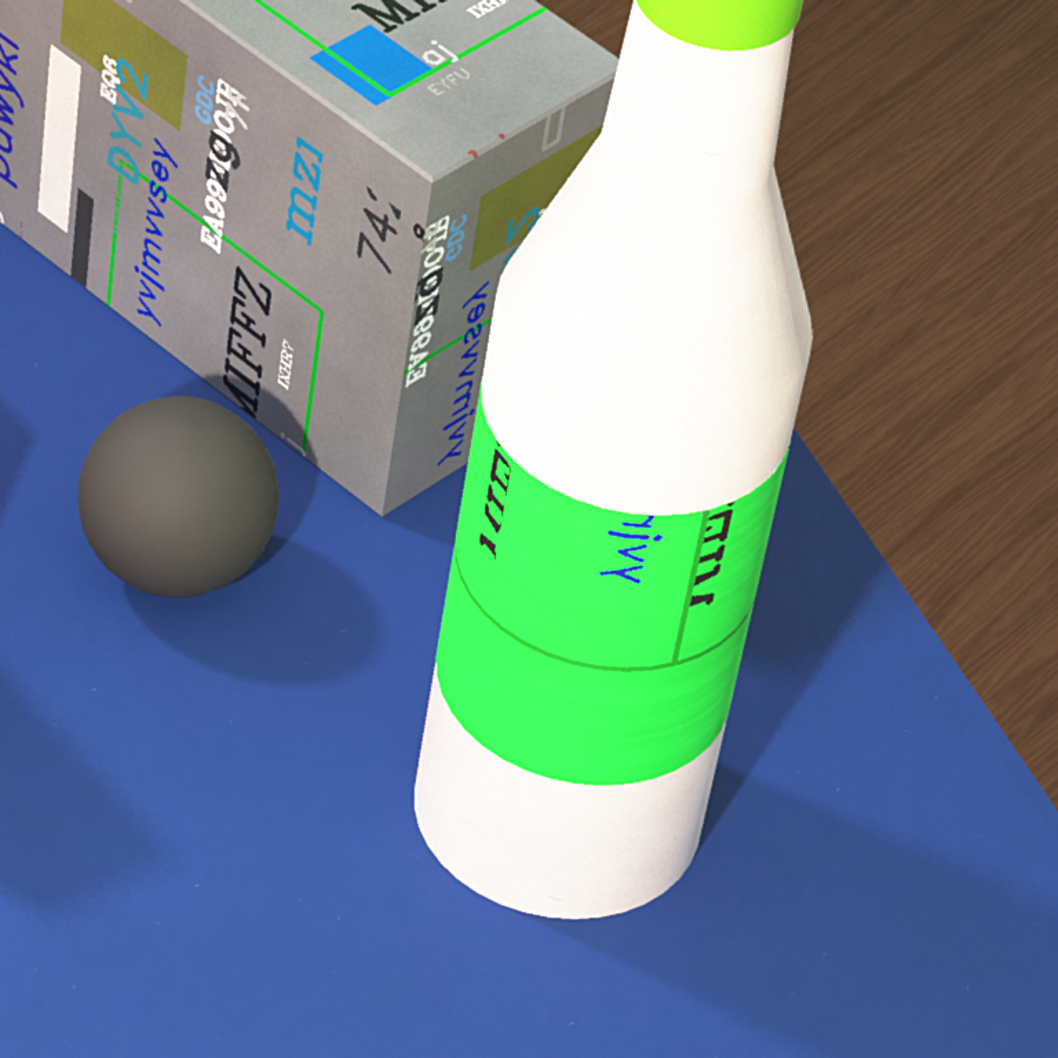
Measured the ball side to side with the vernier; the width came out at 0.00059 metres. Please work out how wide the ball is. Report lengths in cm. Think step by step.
0.00059 metres can't be right, so I'll go by the picture.
Distance from the camera ≈ 103.2 cm
Edge pixels: (88, 452), (267, 541)
Span in pixels = √((267 − 88)² + (541 − 452)²) = 200 px
Focal length ≈ 4900 px
Physical span = distance from the camera × span in pixels / focal length = 103.2 × 200 / 4900 = 4.2 cm
